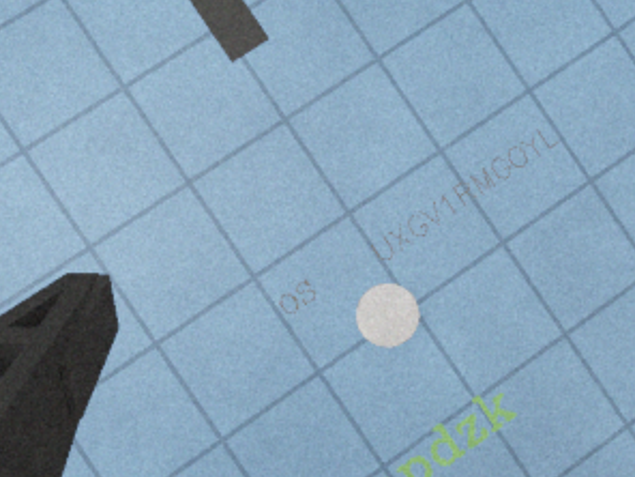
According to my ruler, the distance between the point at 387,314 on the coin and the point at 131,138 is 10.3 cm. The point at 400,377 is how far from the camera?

about 36.7 cm

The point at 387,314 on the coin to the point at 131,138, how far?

10.3 cm

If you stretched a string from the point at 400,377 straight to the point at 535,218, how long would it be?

about 7.2 cm

